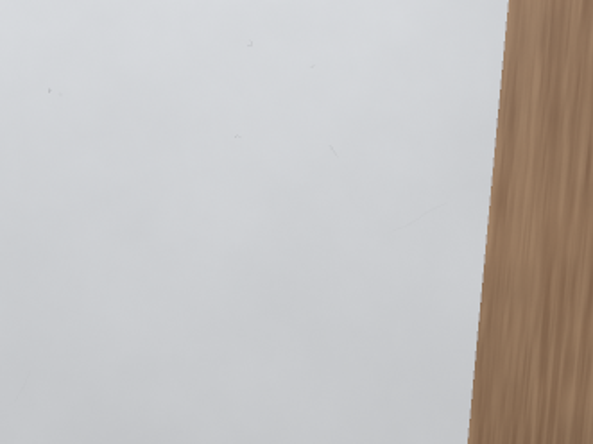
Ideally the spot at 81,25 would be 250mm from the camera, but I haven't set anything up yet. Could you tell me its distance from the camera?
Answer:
322mm
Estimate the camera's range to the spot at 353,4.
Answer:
301mm
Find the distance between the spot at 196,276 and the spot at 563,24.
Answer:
186mm
